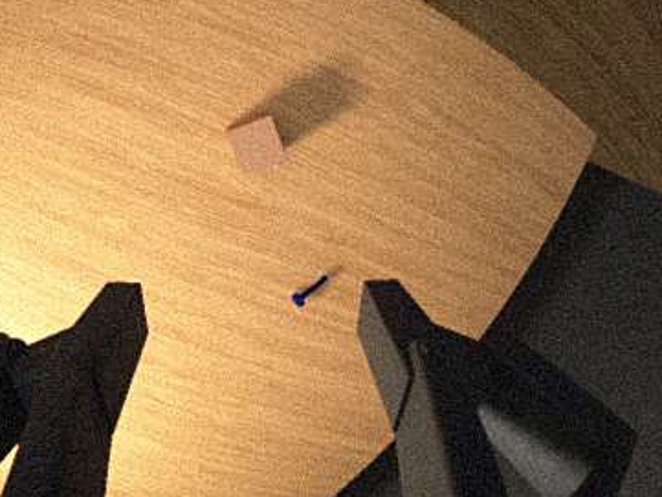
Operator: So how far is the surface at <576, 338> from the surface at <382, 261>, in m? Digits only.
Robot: 0.359
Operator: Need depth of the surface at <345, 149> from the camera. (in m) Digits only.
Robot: 0.325
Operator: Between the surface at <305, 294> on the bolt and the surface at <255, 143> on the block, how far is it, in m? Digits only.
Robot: 0.15
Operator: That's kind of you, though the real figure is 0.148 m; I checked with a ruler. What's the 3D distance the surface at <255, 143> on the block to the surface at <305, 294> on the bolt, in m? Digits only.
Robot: 0.148
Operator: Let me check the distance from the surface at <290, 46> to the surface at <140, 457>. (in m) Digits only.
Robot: 0.52
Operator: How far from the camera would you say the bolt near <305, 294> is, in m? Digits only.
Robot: 0.362
